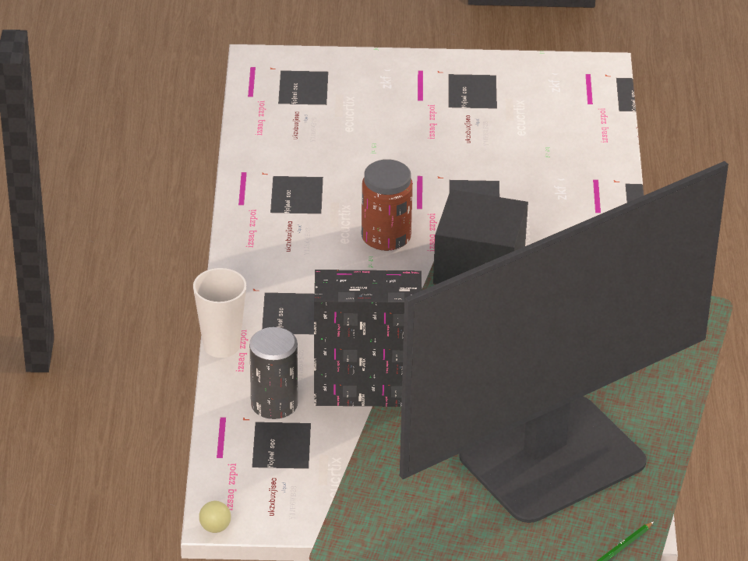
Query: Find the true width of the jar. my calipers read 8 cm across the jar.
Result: 8 cm
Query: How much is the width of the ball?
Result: About 4 cm
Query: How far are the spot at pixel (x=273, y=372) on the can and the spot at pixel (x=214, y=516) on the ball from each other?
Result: About 26 cm
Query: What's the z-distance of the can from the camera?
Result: About 395 cm
